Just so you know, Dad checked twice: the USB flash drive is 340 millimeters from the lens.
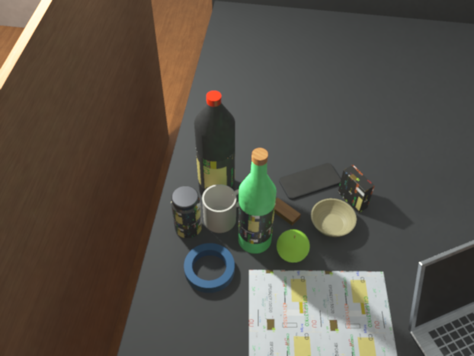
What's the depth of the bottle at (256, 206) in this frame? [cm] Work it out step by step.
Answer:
Actual size ≈ 7.3 cm
Opposite edges: (239, 200), (275, 200)
Apparent size = 275 − 239 = 36 px
Focal length ≈ 560 px
Depth = focal length × actual size ÷ apparent size = 560 × 7.3 ÷ 36 = 113.6 cm
